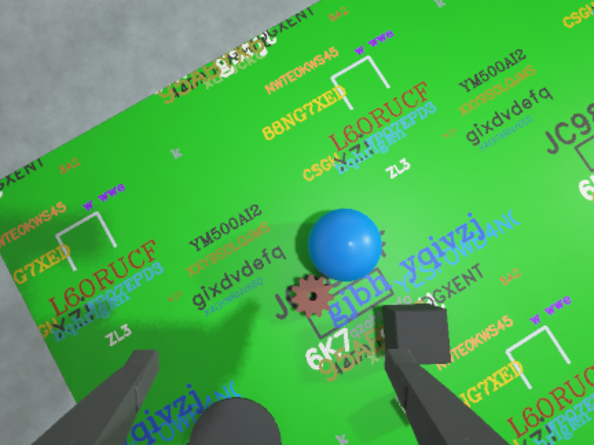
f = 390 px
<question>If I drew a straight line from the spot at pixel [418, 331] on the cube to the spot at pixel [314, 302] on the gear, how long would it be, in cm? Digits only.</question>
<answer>9.4</answer>
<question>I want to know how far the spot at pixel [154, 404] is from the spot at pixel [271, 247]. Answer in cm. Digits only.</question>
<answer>18.6</answer>
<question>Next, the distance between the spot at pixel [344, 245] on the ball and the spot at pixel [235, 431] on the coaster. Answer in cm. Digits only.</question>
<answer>20.7</answer>
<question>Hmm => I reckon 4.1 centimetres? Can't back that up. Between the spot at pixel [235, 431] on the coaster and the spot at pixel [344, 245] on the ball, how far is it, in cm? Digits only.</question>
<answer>20.7</answer>
